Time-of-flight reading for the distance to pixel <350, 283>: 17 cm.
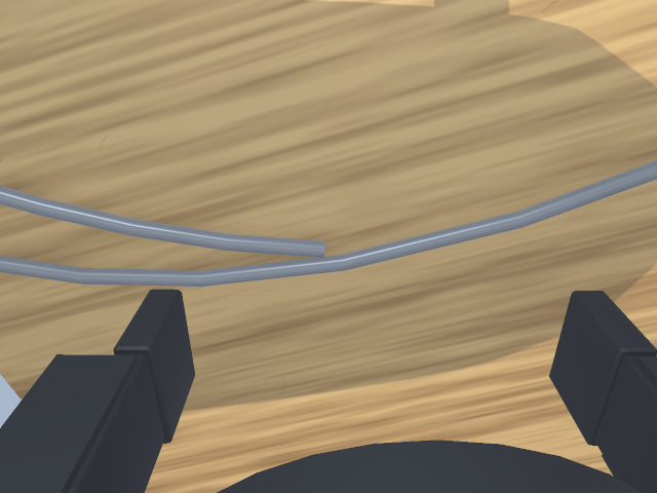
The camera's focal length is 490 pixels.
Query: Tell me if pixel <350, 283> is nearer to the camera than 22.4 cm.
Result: Yes
